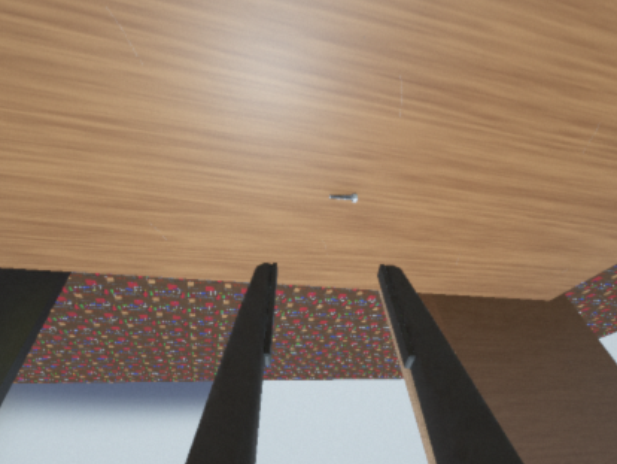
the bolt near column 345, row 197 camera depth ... 23.4 cm.
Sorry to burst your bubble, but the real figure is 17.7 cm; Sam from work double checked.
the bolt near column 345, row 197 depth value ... 17.7 cm.
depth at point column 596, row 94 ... 14.5 cm.
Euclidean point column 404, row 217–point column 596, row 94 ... 11 cm.
